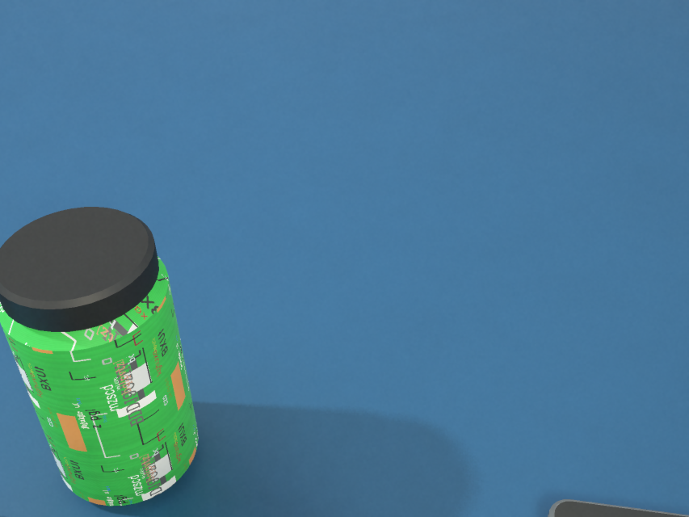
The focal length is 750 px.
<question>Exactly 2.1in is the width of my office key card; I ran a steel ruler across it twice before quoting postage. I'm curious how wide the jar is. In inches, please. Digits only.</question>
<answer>2.4</answer>
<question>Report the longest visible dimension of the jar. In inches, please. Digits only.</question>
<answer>5.2</answer>
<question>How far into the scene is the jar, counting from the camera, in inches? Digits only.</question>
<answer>10.7</answer>
